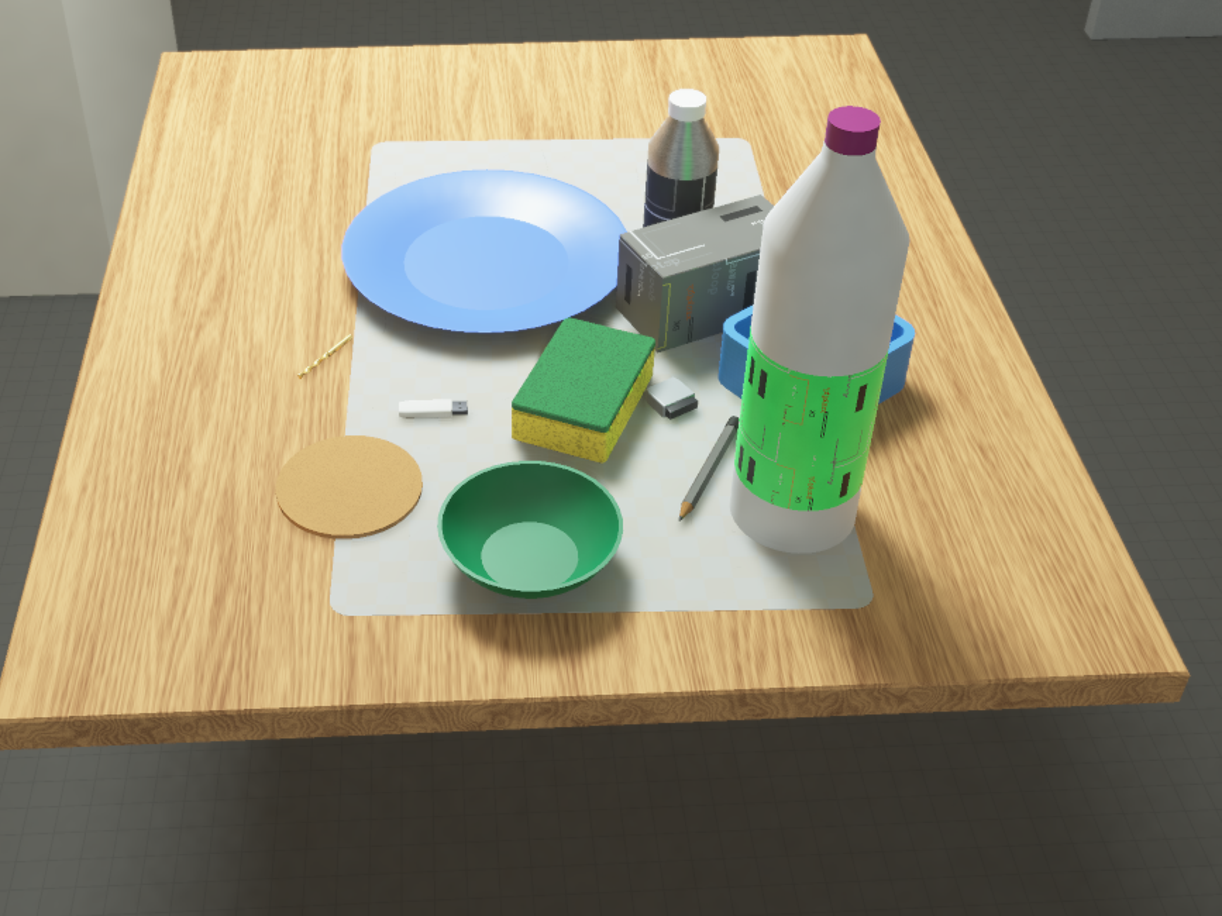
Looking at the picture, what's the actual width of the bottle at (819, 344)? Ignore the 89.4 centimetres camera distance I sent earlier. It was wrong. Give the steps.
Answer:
Distance from the camera ~ 96.8 cm
Edge pixels: (751, 320), (890, 337)
Apparent span = sqrt((890 - 751)**2 + (337 - 320)**2) = 140 px
Focal length ~ 1560 px
True span = distance from the camera * apparent span / focal length = 96.8 * 140 / 1560 = 8.7 cm
